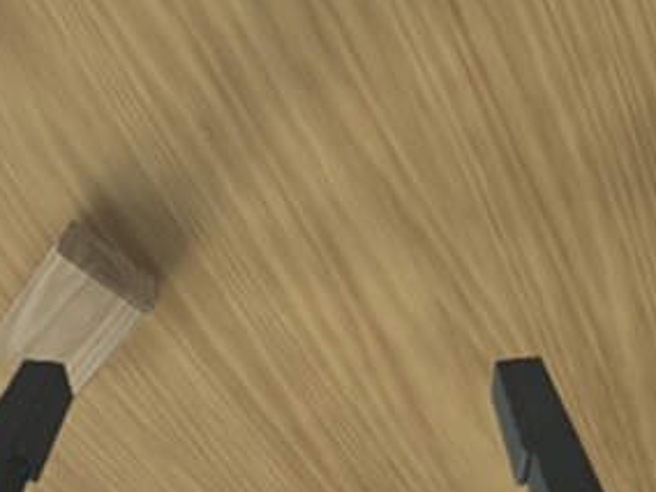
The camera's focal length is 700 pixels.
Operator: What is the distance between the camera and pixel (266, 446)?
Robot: 197 mm.
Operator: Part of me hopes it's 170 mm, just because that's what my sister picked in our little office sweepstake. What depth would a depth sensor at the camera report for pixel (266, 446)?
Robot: 197 mm.
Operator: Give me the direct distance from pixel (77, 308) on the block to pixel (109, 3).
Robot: 70 mm.
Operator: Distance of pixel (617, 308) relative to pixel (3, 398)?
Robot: 151 mm.
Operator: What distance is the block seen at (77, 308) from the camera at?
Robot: 156 mm.
